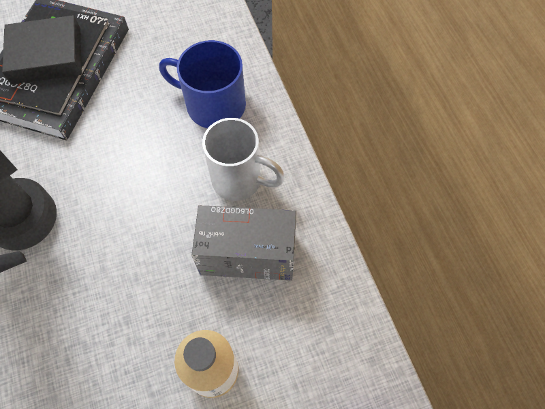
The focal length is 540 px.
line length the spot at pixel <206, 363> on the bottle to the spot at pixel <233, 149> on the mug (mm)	305
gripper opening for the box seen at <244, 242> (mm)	114
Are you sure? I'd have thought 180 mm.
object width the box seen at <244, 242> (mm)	114
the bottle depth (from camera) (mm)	515
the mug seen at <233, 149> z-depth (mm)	722
